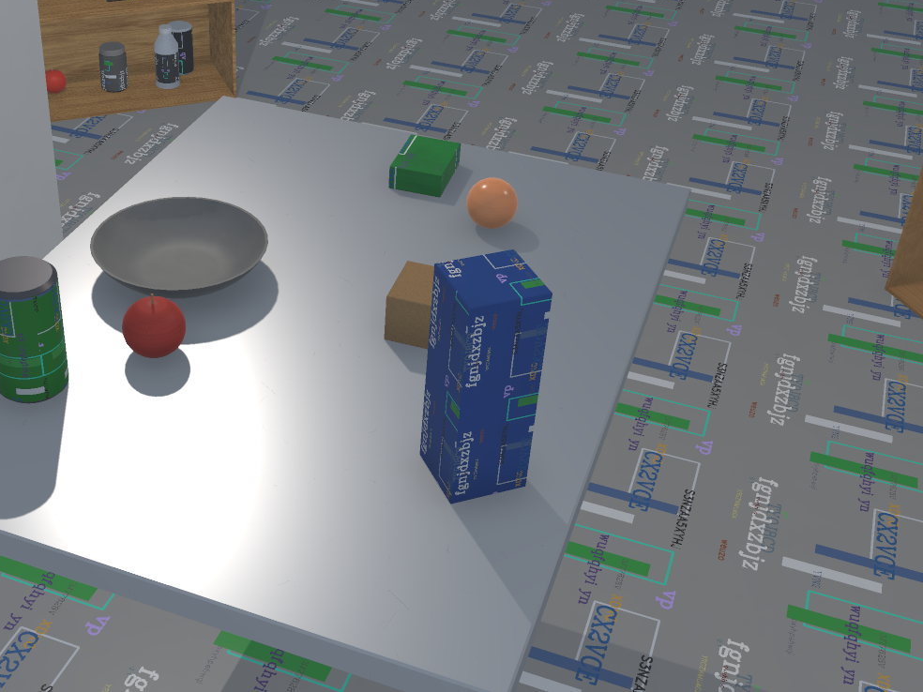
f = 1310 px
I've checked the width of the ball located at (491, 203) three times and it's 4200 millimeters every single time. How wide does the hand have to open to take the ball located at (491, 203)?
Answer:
Roughly 55 millimeters. The 4200 millimeters figure must have the wrong number or unit.
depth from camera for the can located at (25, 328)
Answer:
1137 millimeters.
